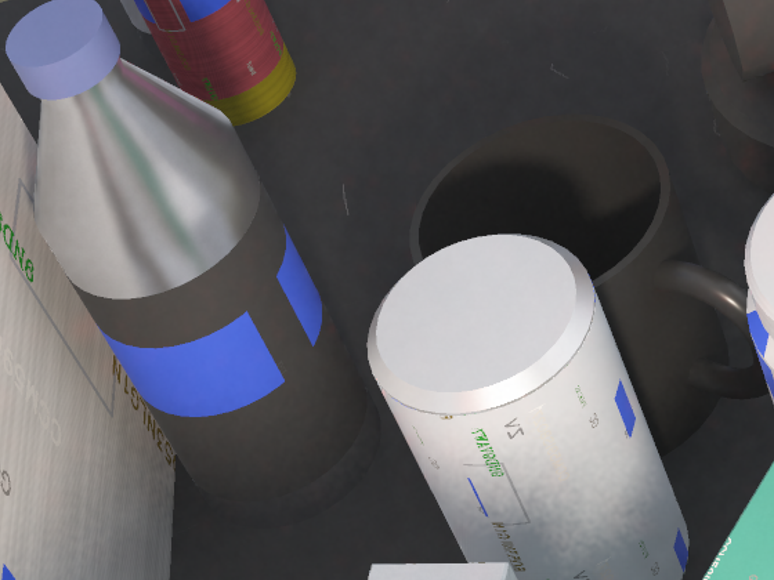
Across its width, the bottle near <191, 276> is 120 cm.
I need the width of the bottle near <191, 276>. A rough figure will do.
Roughly 6 cm. The 120 cm figure must have the wrong number or unit.
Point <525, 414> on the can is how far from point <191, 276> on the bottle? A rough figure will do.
I get 13 cm.
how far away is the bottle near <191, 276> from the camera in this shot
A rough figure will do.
I'd say 70 cm.
